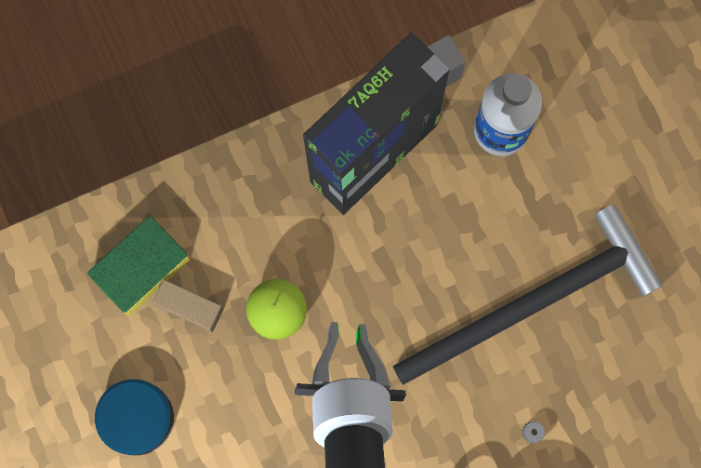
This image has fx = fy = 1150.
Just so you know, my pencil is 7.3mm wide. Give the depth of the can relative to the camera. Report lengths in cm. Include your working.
Actual size ≈ 8.8 cm
Endpoints: (99, 400), (168, 435)
Size in the image = sqrt((168 - 99)^2 + (435 - 400)^2) = 77 px
Depth = focal length * actual size / size in the image = 1150 * 8.8 / 77 = 131.4 cm
